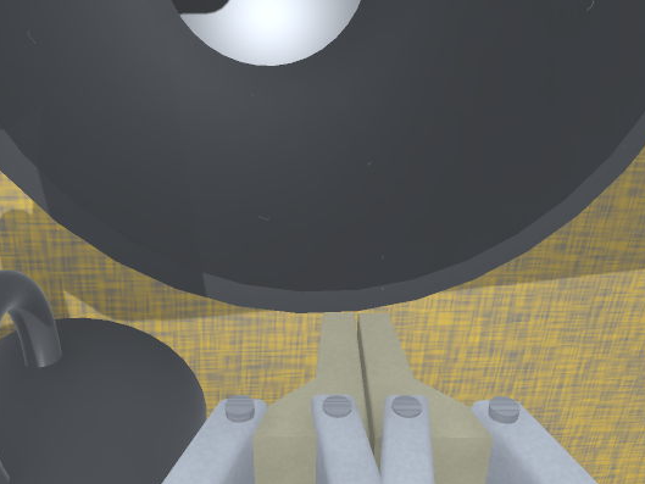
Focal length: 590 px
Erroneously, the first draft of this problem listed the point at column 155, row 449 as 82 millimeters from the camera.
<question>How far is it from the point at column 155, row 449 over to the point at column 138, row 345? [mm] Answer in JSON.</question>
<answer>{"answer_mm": 40}</answer>
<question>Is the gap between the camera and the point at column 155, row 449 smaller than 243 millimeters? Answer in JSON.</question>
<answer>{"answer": true}</answer>
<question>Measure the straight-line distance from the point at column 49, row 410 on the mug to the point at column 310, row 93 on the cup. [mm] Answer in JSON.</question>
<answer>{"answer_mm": 102}</answer>
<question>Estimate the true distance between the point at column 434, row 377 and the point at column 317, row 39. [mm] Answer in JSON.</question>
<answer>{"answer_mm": 128}</answer>
